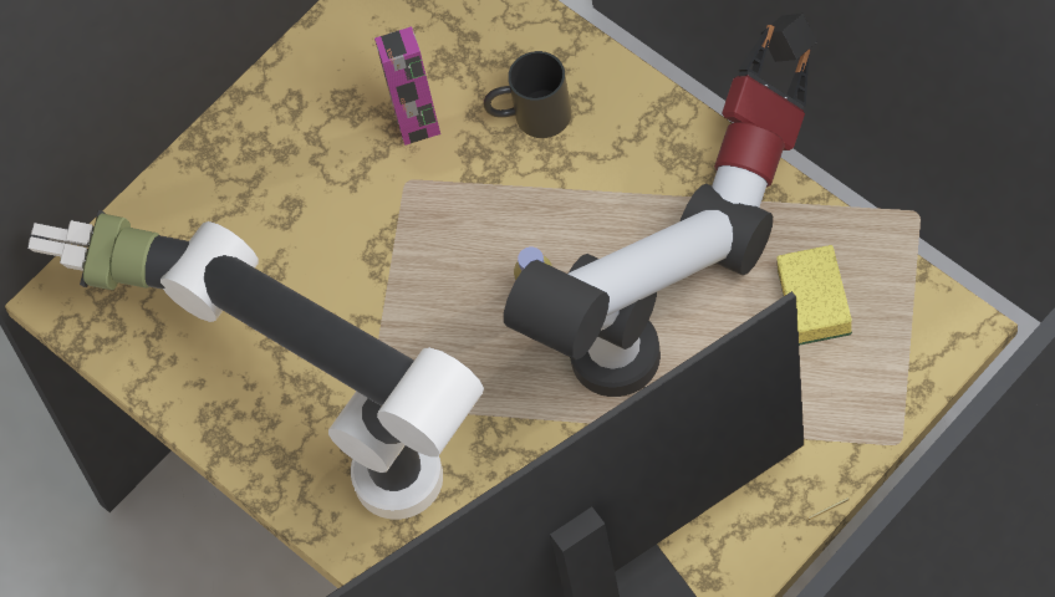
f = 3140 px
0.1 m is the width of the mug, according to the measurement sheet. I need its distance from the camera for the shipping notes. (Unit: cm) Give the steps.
Real size = 10.0 cm, as given
Edges: (508, 78), (571, 110)
Size in pixels = √((571 - 508)² + (110 - 78)²) = 71 px
Distance from the camera = focal length · real size / size in pixels = 3140 · 10.0 / 71 = 442.3 cm
